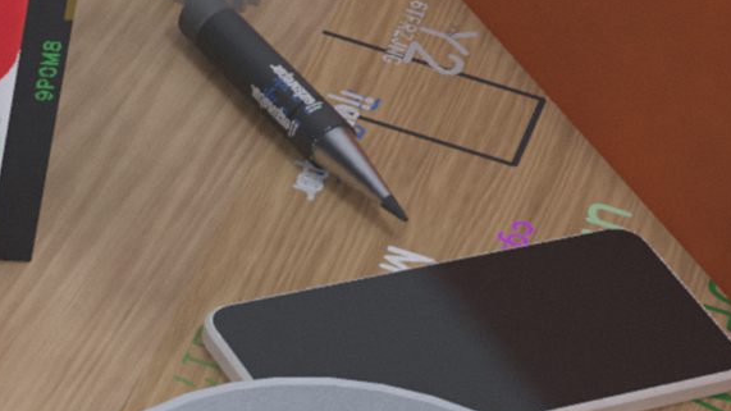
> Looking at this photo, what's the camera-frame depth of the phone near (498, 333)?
Approx. 1.41 m.
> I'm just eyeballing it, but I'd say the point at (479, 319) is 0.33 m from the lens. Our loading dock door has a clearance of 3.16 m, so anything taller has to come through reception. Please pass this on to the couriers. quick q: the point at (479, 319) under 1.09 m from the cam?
No.
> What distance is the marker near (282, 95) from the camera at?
Approx. 1.48 m.
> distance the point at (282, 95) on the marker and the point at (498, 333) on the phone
Approx. 0.12 m.
